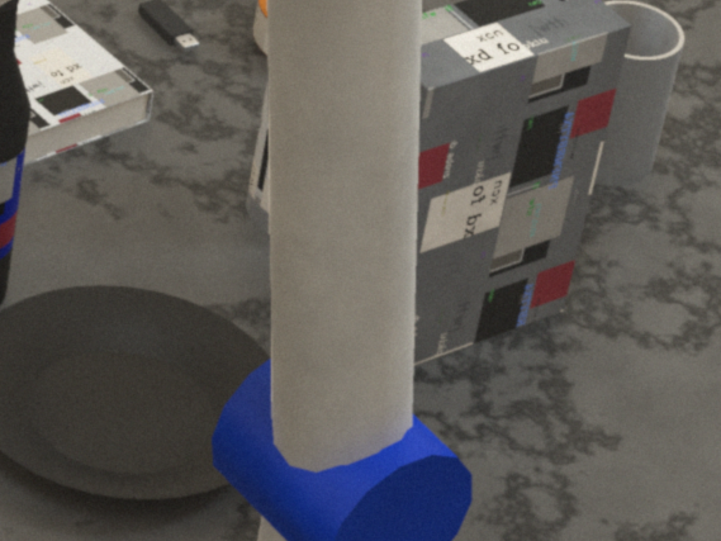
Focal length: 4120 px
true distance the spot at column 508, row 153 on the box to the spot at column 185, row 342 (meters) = 0.23
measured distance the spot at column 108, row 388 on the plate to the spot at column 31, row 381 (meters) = 0.05
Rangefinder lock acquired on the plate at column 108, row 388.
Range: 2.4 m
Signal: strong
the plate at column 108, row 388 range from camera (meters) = 2.4
